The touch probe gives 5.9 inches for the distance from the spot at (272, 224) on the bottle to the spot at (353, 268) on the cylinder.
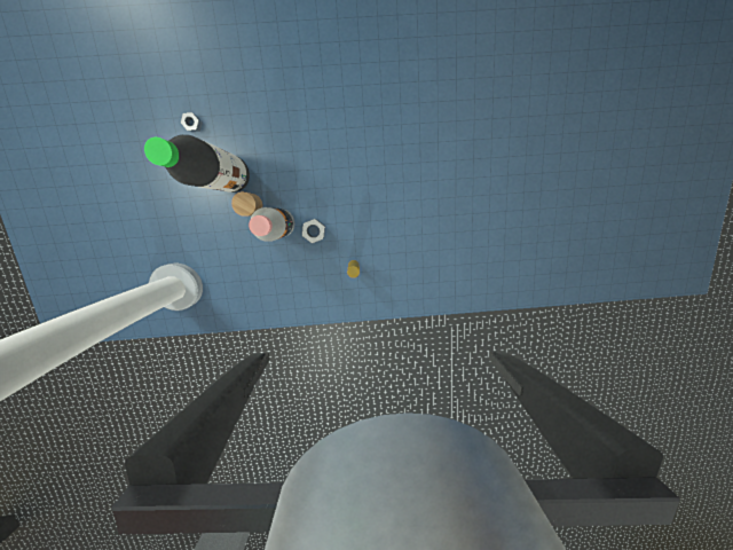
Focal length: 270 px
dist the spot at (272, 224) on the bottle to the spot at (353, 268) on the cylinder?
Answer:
It comes to 5.9 inches.
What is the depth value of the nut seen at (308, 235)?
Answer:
It's 19.9 inches away.
